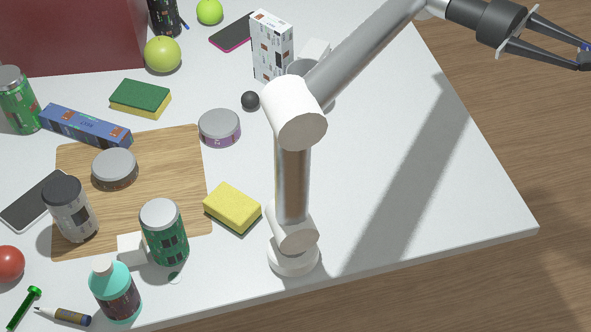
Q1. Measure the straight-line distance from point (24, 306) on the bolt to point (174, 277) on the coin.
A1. 0.246 m

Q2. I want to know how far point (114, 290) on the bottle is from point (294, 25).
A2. roughly 0.816 m

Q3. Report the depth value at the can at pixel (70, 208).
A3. About 1.029 m.

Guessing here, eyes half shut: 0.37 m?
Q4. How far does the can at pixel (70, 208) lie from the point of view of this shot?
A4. 1.029 m or so.

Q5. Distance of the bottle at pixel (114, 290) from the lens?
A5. I'd estimate 0.932 m.

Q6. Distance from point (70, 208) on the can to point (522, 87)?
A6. Looks like 1.932 m.

